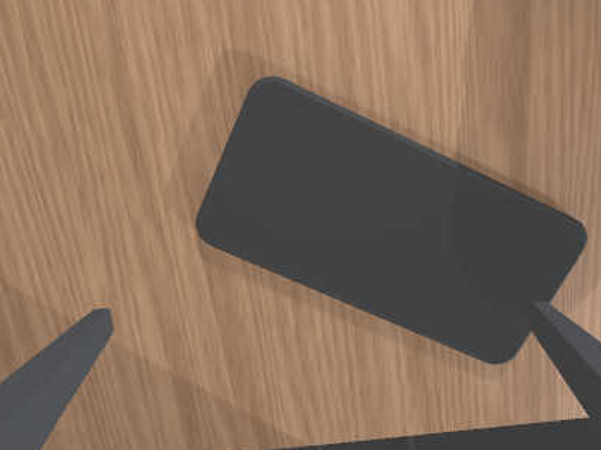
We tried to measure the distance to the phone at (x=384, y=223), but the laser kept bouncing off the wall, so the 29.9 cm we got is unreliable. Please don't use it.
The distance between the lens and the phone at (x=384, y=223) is 21.3 cm.
